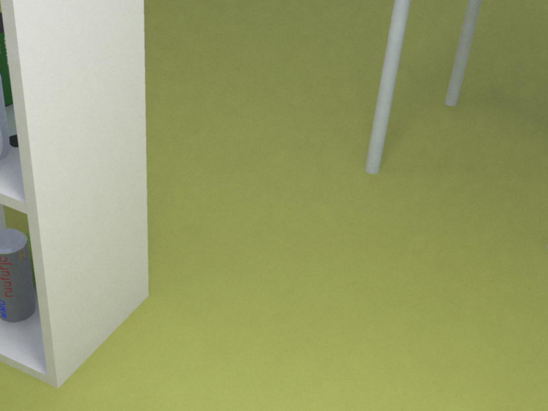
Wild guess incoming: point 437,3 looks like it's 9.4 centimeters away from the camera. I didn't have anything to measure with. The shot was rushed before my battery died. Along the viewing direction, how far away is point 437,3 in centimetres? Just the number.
235.3
